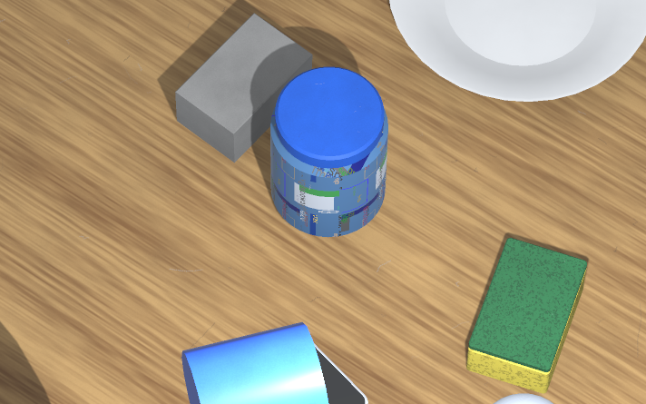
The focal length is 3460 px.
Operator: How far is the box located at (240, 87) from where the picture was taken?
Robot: The box located at (240, 87) sits about 2.5 metres away.
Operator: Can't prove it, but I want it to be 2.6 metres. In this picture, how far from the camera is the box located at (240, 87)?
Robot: 2.5 metres from the camera.
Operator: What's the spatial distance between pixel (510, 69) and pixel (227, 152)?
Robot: 0.2 metres
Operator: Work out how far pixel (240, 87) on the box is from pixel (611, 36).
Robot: ~0.3 metres
